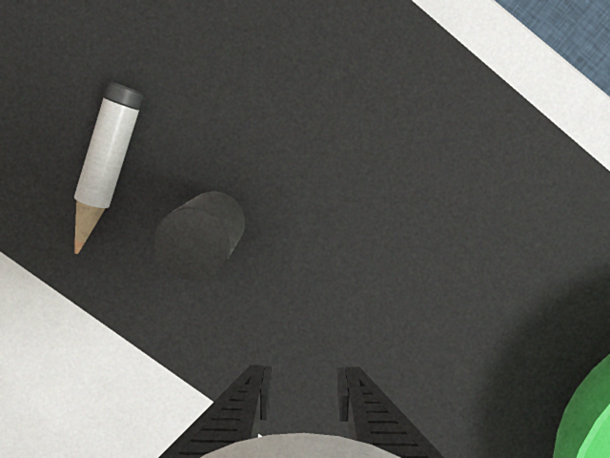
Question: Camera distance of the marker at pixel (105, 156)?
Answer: 24.7 centimeters.

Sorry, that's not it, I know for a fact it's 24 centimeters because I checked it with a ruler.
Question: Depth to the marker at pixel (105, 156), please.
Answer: 24 centimeters.

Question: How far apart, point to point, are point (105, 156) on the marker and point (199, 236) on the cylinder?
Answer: 7 centimeters.

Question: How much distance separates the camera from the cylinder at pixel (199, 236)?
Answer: 20.8 centimeters.

